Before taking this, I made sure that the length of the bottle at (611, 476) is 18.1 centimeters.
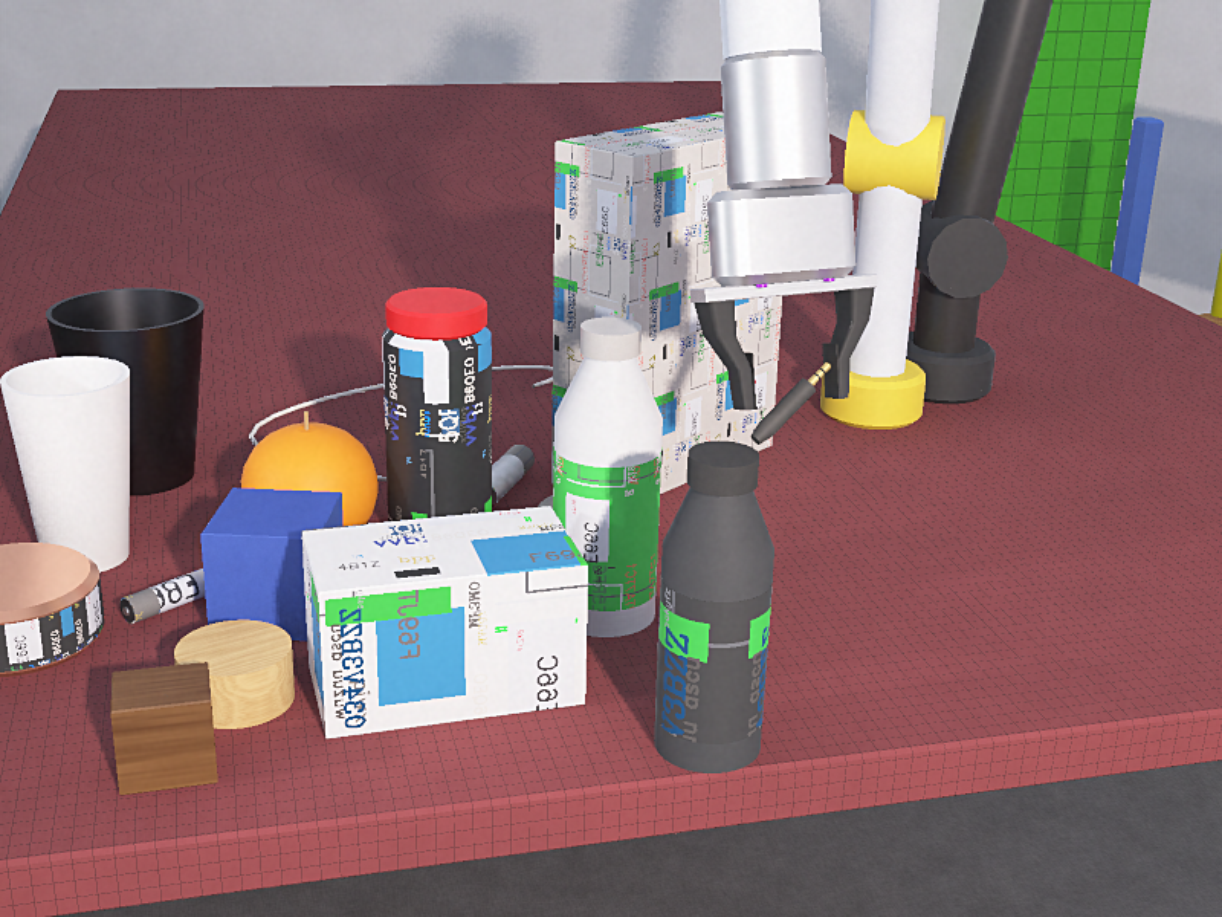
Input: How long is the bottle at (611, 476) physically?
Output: 18.1 centimeters
